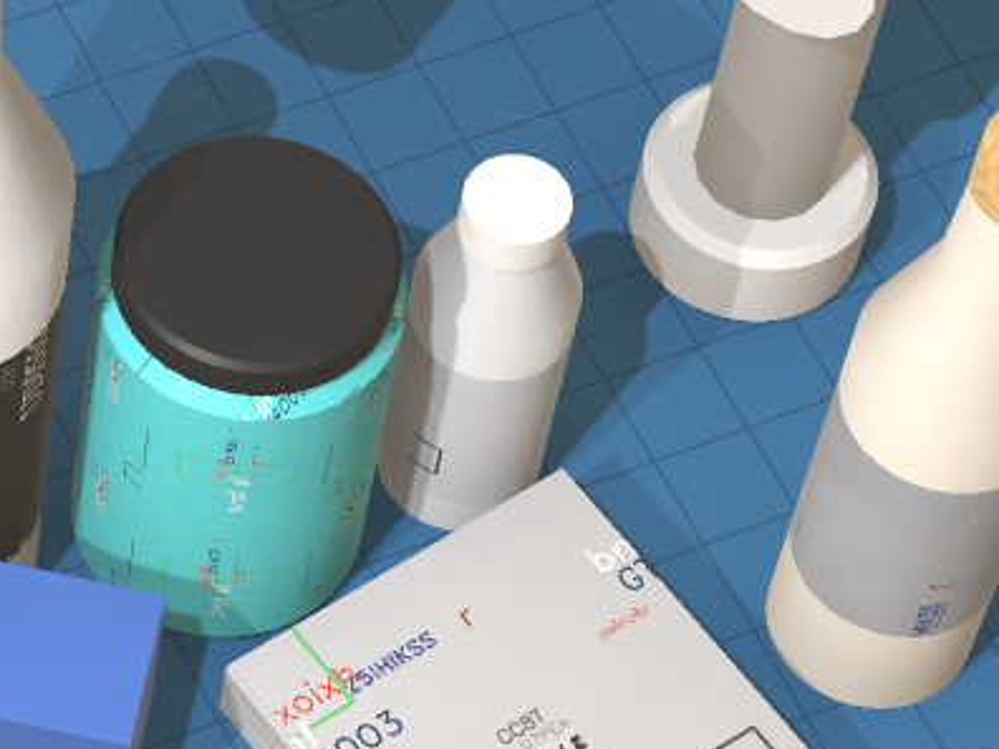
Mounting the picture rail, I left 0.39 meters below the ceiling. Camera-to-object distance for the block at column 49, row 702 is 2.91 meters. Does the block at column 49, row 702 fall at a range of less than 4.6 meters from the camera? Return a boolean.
True
